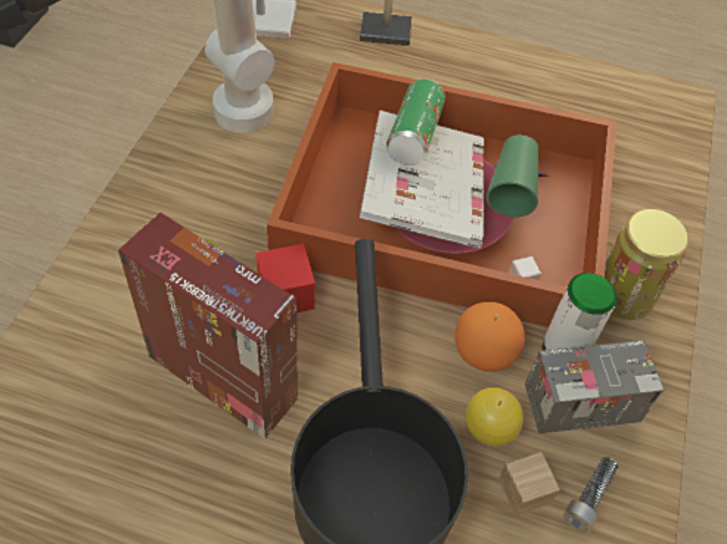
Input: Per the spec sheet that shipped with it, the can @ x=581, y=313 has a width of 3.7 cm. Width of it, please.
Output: 3.7 cm
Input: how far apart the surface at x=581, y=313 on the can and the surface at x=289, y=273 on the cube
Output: 24.3 cm
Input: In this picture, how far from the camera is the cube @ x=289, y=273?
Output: 72.1 cm
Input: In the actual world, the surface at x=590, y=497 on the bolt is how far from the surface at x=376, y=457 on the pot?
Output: 16.5 cm
